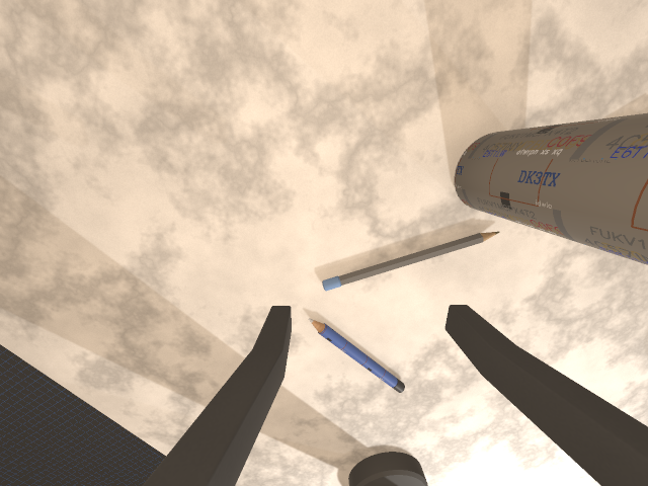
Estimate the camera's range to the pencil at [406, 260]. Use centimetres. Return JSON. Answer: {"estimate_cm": 18.6}
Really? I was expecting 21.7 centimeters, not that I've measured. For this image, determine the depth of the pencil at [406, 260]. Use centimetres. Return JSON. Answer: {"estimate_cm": 18.6}
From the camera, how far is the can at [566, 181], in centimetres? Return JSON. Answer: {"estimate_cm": 9.6}
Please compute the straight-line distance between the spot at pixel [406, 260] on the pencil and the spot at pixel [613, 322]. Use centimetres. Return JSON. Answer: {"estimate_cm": 22.6}
